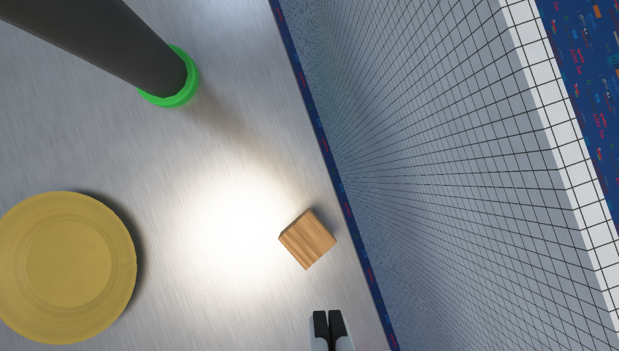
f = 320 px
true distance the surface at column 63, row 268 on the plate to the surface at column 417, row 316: 68.6 centimetres
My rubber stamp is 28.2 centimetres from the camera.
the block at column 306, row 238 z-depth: 42.9 centimetres
